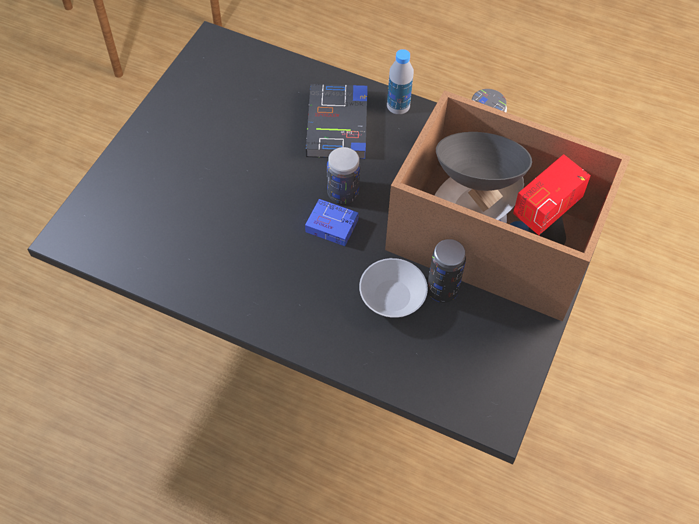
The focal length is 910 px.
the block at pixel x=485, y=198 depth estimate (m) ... 1.75
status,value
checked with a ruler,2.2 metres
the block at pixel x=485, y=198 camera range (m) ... 2.2
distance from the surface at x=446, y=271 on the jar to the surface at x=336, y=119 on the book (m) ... 0.63
